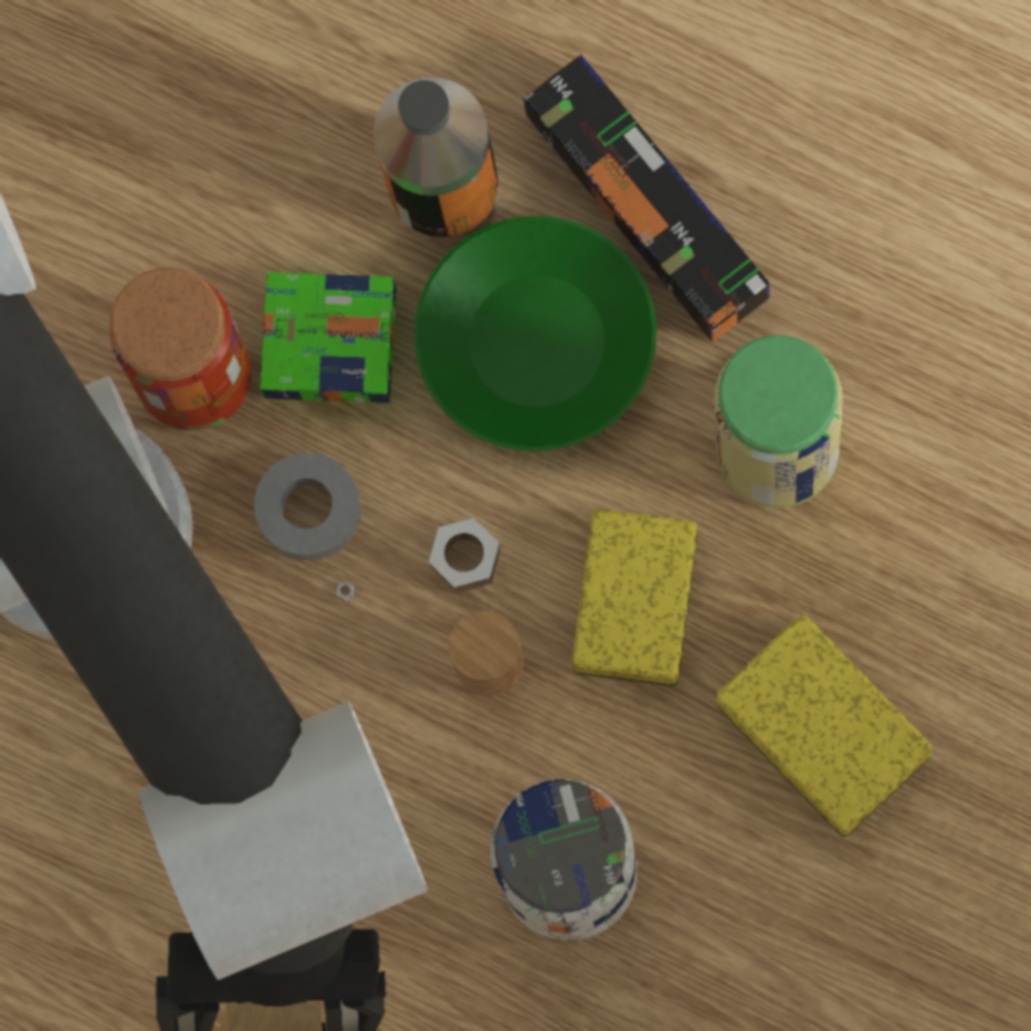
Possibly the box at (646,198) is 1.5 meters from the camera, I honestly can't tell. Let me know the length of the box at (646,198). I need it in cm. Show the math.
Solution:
Distance ≈ 275.7 cm
Opposite edges: (549, 79), (745, 317)
Size in the image = √((745 − 549)² + (317 − 79)²) = 308 px
Focal length ≈ 4450 px
True size = distance × size in the image / focal length = 275.7 × 308 / 4450 = 19.1 cm
